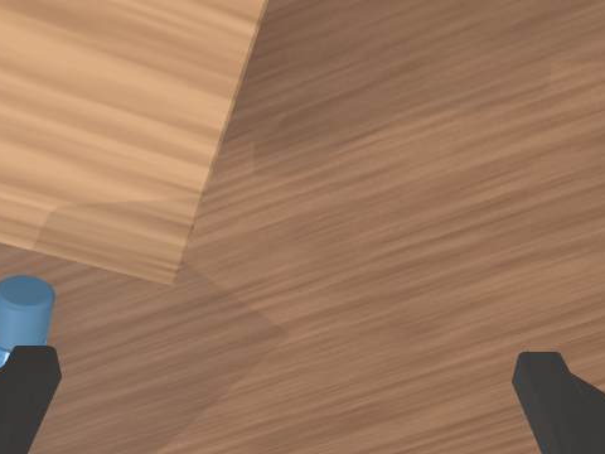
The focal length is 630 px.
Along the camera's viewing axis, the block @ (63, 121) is 8 cm out.
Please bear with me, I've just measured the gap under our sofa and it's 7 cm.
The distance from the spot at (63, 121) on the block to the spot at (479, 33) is 8.4 cm.
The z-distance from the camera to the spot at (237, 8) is 7.5 cm.
